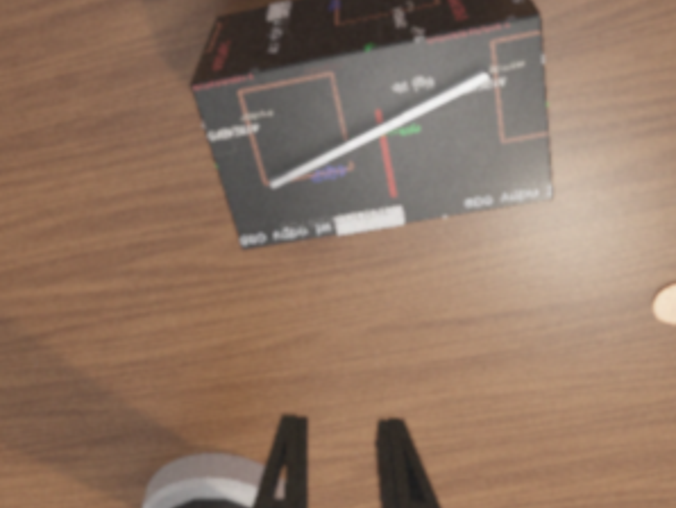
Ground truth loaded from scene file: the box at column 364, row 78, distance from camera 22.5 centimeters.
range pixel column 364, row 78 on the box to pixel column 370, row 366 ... 18 centimeters
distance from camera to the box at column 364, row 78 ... 22.5 centimeters
